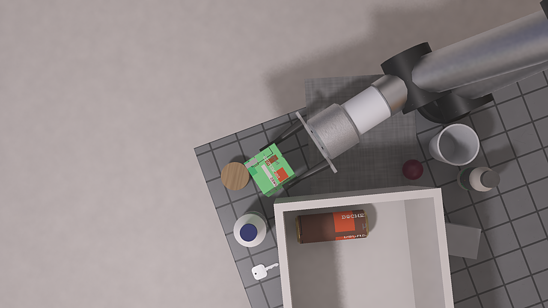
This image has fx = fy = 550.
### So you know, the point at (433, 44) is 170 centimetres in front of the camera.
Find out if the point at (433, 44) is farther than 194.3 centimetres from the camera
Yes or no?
No

